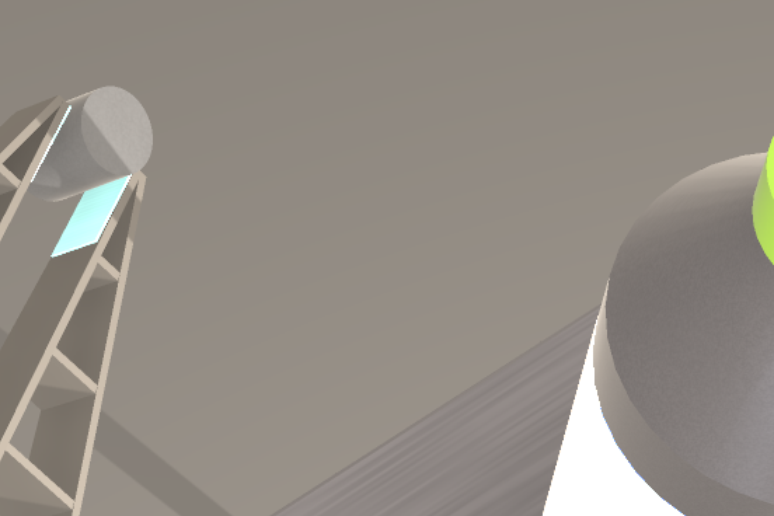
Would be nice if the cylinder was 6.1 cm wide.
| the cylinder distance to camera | 100 cm. |
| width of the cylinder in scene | 2.5 cm. |
